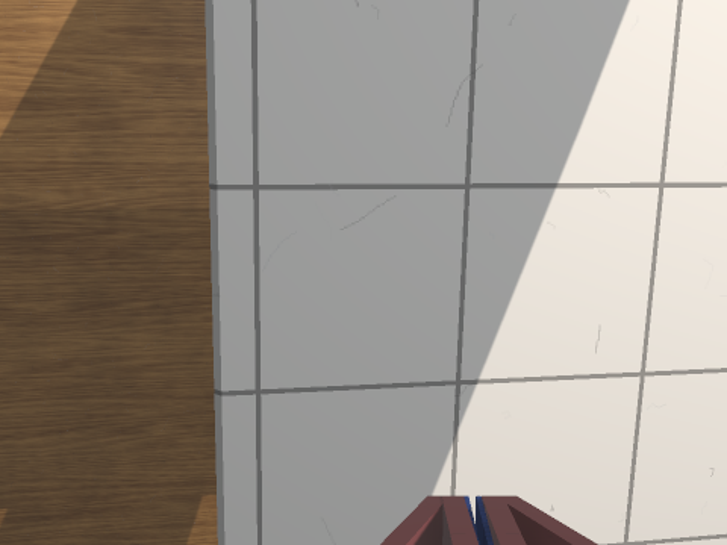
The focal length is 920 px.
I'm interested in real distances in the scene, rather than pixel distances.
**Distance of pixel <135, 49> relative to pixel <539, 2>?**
The distance is about 847 mm.

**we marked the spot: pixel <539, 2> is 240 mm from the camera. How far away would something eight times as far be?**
That comes to 1920 mm.

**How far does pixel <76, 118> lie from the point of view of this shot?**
The camera is 1020 mm from pixel <76, 118>.

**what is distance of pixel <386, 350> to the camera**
Depth: 258 mm.

